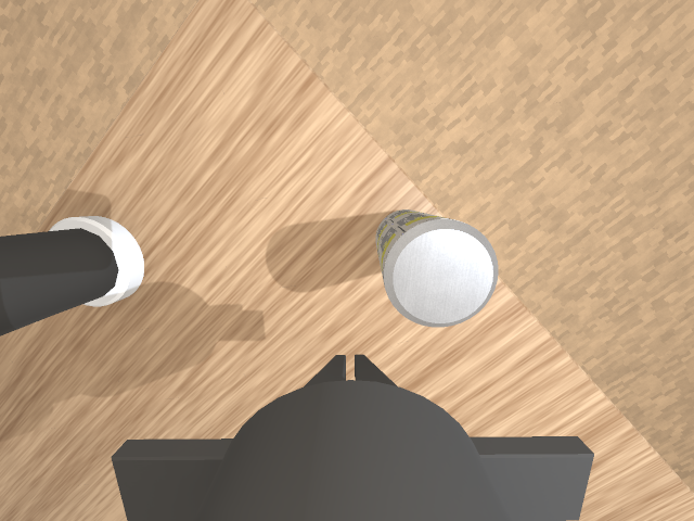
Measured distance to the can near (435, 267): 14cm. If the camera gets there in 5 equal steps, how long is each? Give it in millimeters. 28
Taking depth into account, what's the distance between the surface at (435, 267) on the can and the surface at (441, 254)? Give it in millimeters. 7
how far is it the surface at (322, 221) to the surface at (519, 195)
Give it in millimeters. 1210
